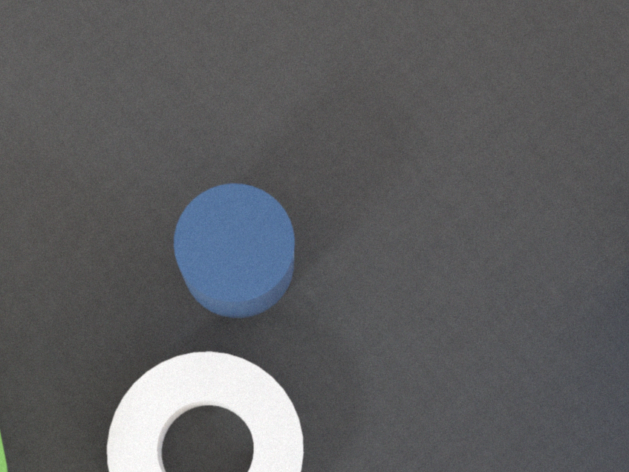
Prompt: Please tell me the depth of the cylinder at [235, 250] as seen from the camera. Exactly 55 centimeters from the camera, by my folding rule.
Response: 55 centimeters

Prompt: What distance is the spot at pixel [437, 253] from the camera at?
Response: 60 centimeters

